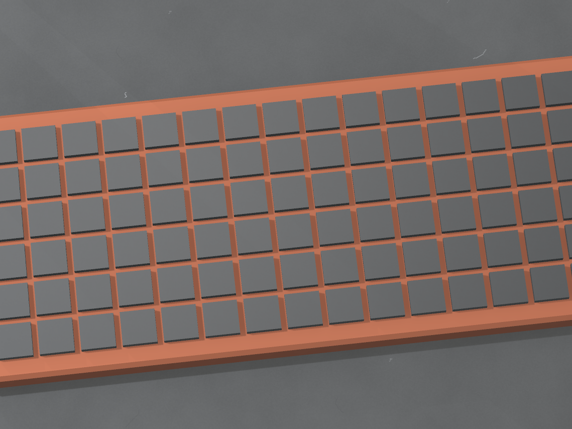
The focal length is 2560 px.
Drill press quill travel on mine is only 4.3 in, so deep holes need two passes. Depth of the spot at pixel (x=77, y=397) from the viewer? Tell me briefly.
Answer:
Roughly 46.4 in from the viewpoint.
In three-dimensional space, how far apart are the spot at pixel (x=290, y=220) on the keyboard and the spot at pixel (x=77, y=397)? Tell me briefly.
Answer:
Somewhere around 5 in.
